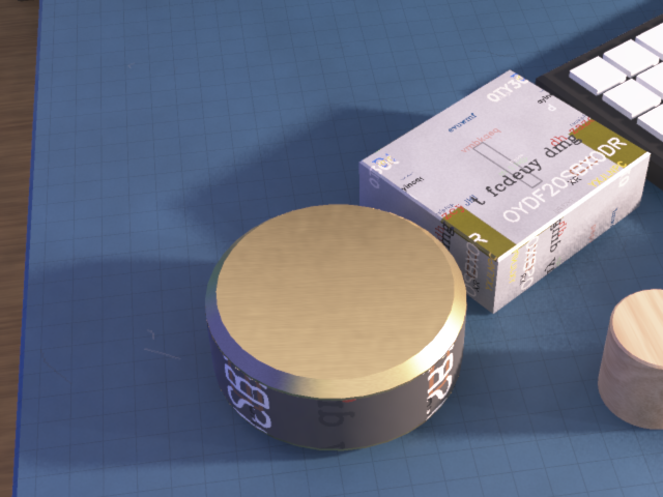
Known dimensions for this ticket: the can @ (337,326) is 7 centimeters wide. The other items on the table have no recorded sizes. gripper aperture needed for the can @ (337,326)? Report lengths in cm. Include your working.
True size = 7.0 cm (as stated)
There's nothing to calculate: the width is 7.0 cm.
